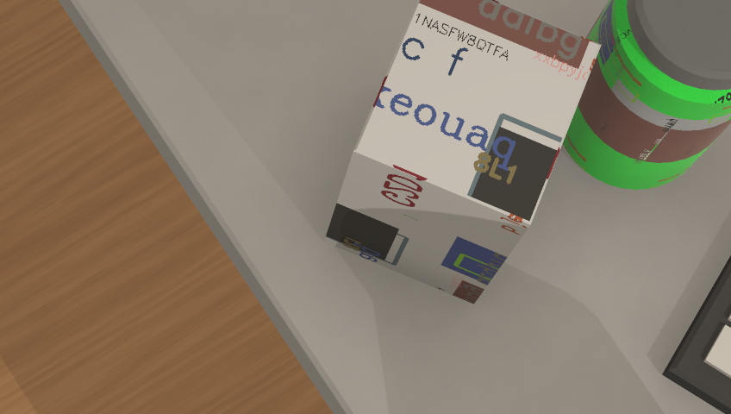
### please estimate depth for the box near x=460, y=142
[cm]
64.9

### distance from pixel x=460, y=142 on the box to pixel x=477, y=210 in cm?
2.3

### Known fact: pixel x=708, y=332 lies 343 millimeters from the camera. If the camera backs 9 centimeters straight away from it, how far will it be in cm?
43.3

